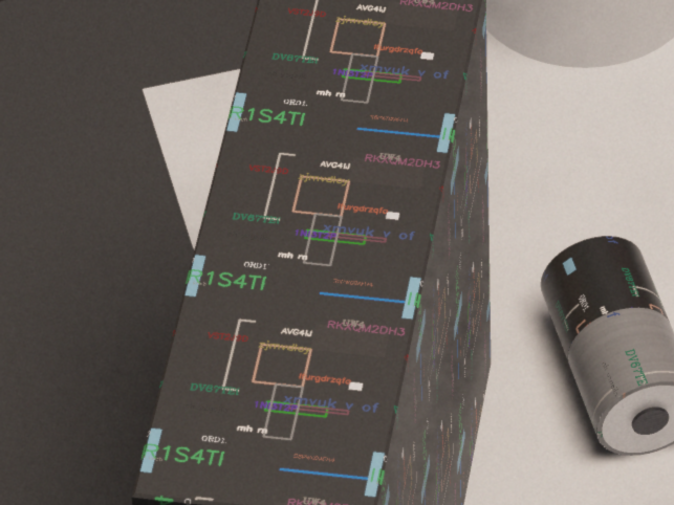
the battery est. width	0.03 m
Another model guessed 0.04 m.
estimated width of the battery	0.03 m
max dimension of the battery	0.07 m
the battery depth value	1.31 m
